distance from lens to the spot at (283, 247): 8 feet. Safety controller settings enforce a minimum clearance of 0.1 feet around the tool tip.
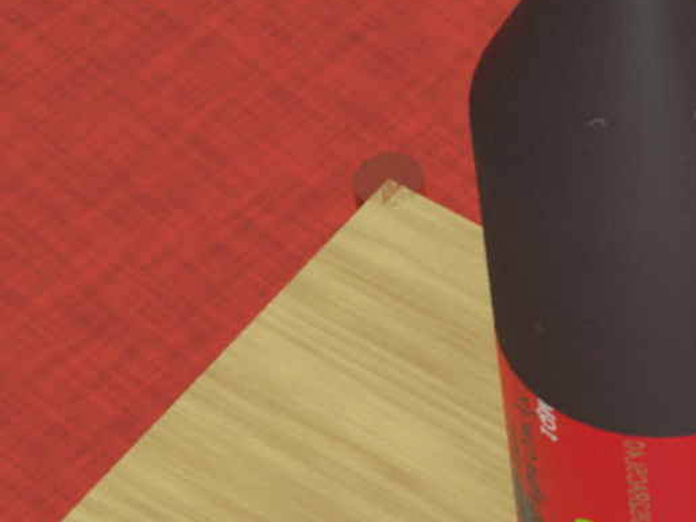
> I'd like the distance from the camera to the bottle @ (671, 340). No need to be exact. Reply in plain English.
The camera depth at the bottle @ (671, 340) is 5 feet.
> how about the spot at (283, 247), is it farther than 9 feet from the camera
no
